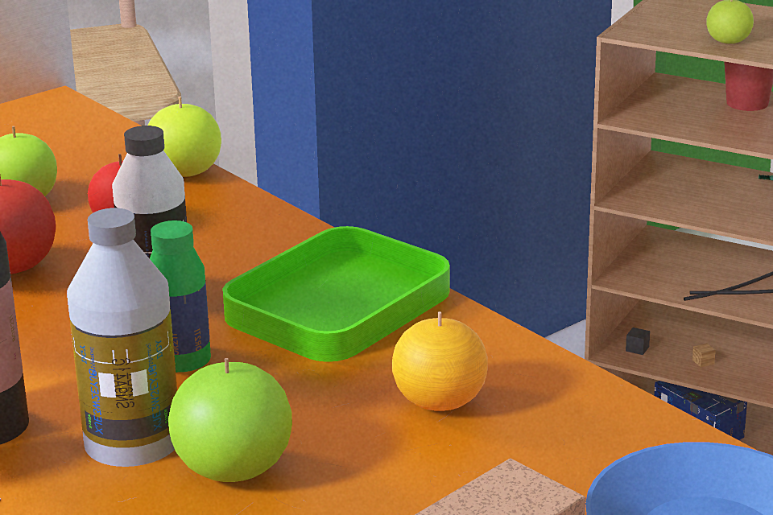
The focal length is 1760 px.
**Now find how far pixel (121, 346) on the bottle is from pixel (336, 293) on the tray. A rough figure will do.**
0.29 m

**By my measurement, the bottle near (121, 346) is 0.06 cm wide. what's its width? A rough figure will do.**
Roughly 0.06 m. The 0.06 cm figure must have the wrong number or unit.

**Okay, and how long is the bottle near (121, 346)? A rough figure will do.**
0.18 m

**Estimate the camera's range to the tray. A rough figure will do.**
1.39 m

